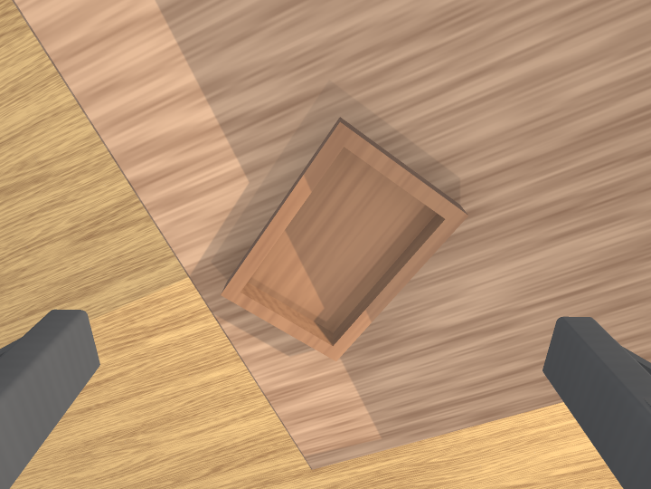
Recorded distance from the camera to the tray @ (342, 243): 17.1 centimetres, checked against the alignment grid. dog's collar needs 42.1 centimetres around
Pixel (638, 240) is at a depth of 17 centimetres.
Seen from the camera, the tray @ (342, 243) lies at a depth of 17.1 centimetres.
